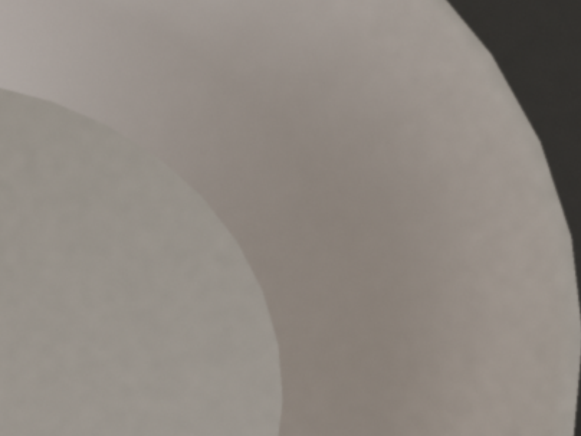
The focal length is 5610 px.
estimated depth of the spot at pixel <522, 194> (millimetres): 712
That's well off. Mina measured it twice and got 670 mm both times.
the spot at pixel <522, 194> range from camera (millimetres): 670
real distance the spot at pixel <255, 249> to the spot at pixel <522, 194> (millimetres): 35
